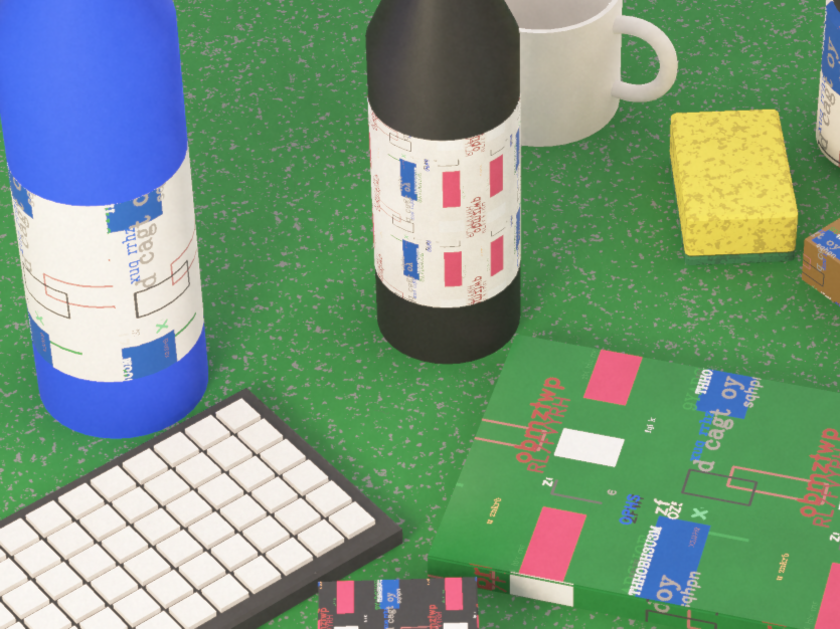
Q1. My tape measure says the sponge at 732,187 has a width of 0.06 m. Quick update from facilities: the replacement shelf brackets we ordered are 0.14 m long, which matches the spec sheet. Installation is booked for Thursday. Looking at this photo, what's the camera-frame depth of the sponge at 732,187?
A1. 1.63 m

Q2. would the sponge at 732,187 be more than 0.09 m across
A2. no

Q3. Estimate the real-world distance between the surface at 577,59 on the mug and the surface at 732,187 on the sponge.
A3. 0.11 m

